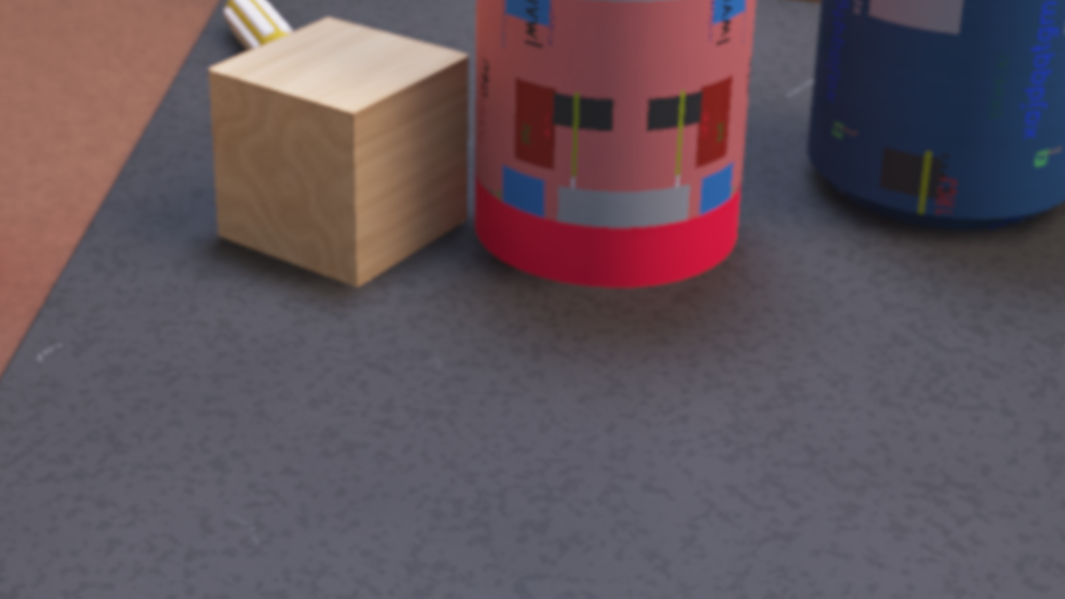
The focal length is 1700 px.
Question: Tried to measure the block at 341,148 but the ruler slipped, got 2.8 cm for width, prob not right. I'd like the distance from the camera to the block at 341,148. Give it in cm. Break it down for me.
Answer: True size ≈ 5.9 cm
Edge pixels: (214, 150), (467, 154)
Size in pixels = √((467 - 214)² + (154 - 150)²) = 253 px
Distance = focal length × true size / size in pixels = 1700 × 5.9 / 253 = 39.6 cm
